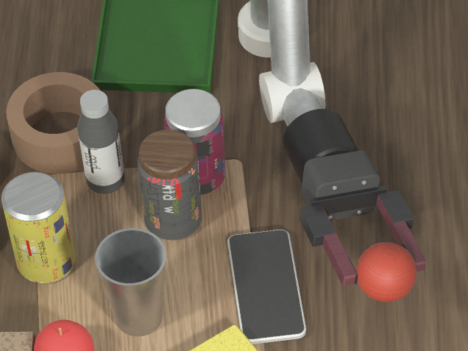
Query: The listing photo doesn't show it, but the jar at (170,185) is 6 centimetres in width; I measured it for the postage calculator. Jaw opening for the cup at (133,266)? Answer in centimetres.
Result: 6cm wide.
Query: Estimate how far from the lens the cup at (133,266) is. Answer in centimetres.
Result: 167cm.
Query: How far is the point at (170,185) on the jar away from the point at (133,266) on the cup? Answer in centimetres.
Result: It comes to 9cm.
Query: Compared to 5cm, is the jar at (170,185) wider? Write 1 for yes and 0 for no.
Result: 1
